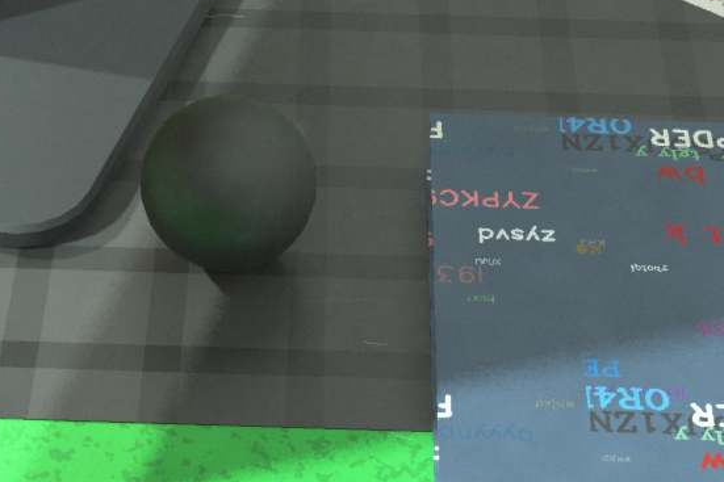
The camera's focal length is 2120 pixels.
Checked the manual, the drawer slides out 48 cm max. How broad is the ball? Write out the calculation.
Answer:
Distance from the camera ≈ 67.0 cm
Edges: (141, 183), (316, 183)
Apparent span = 316 − 141 = 175 px
Real span = distance from the camera × apparent span ÷ focal length = 67.0 × 175 ÷ 2120 = 5.5 cm
